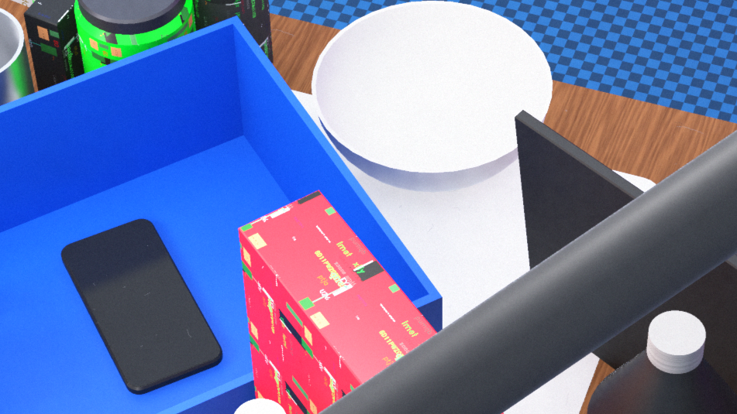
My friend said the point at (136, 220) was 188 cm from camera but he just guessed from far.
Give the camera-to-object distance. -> 166 cm
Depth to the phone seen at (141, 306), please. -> 160 cm
